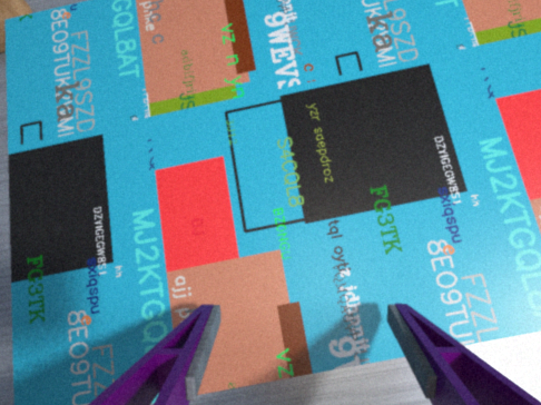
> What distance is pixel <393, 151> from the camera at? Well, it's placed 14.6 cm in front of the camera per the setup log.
14.6 cm
